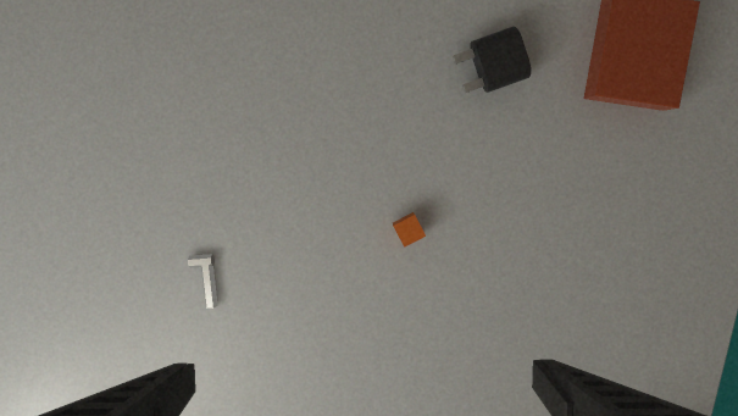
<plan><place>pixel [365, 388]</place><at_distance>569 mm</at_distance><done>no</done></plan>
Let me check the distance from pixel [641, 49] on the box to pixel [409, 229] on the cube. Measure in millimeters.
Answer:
207 mm
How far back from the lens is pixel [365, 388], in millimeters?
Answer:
422 mm
